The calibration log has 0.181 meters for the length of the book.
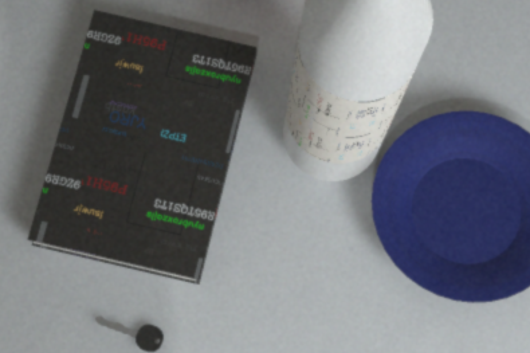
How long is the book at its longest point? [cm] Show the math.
Real size ≈ 18.1 cm, as given
So the length is 18.1 cm.
